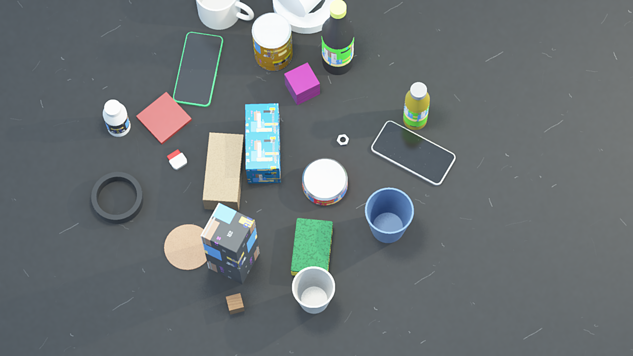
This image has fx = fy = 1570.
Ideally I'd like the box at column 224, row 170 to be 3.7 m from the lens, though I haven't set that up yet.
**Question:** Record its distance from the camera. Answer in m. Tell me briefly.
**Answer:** That's 2.92 m.

